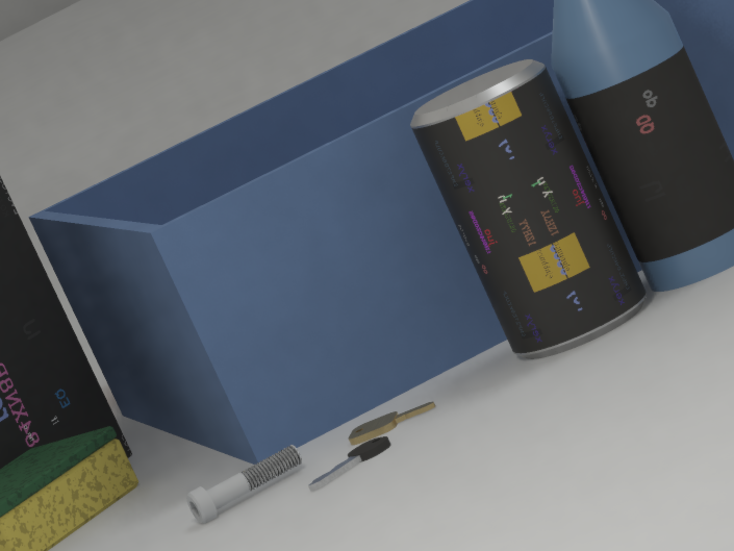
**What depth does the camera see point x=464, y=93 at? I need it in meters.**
1.59 meters.

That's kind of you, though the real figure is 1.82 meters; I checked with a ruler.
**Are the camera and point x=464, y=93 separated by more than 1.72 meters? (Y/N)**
Y.

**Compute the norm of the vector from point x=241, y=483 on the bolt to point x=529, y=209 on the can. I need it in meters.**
0.2 meters.

